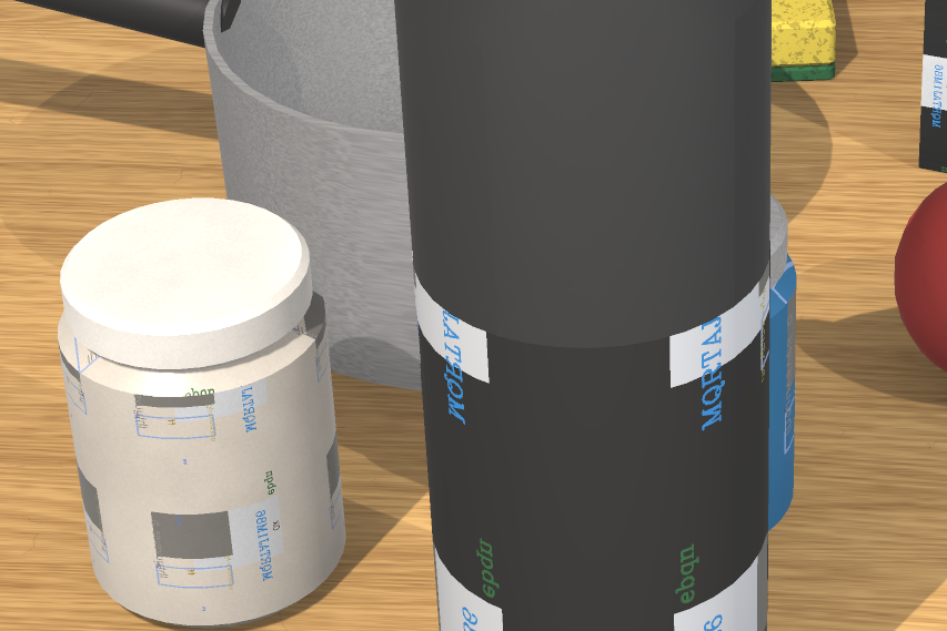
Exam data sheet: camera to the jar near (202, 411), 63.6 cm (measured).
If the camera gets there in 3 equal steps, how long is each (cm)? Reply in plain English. It works out to 21.2 cm.
